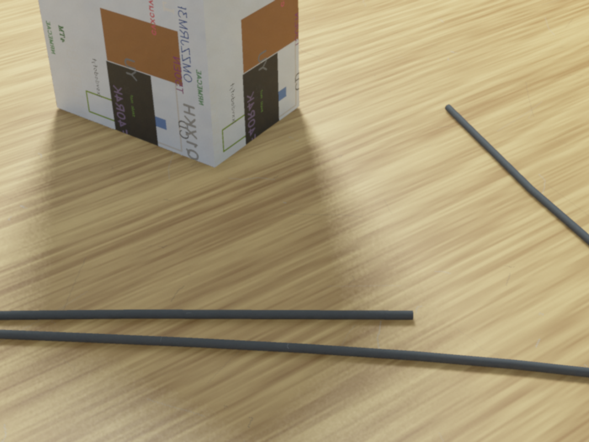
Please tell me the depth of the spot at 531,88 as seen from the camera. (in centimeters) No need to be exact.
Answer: 44 cm.
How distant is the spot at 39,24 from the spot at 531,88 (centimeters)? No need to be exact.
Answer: 25 cm.
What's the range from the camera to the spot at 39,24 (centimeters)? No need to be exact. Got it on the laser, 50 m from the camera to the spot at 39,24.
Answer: I think there's been a mix-up: it looks like 50 cm, not 50 m.
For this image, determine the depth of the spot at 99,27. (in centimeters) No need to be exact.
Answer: 39 cm.
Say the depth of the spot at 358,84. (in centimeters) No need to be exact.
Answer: 45 cm.
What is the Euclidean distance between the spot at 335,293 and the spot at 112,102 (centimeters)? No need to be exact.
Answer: 14 cm.
